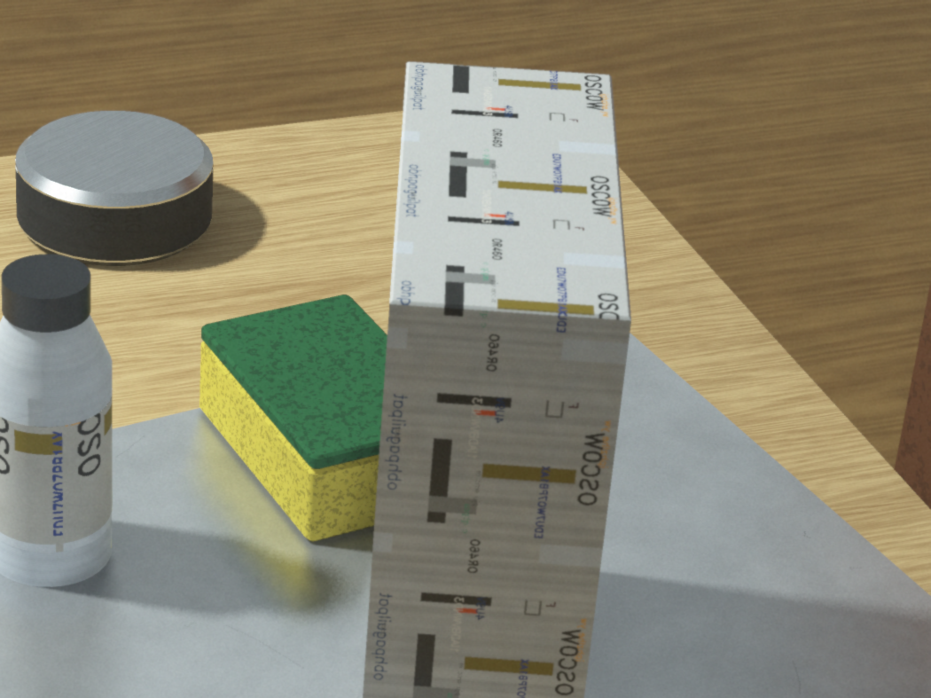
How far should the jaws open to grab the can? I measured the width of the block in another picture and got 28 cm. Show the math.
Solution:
Depth ≈ 111.5 cm
Opposite edges: (16, 188), (212, 188)
Size in pixels = 212 - 16 = 196 px
Focal length ≈ 2620 px
Physical size = depth * size in pixels / focal length = 111.5 * 196 / 2620 = 8.3 cm
